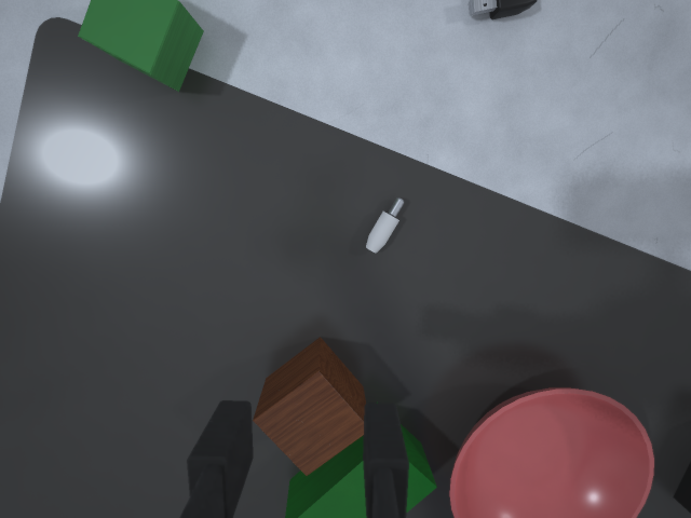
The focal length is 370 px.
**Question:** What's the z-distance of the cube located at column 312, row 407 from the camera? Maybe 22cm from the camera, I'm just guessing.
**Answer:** 19.5cm

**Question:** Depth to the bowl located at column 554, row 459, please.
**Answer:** 25.6cm

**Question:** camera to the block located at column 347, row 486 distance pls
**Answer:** 21.3cm

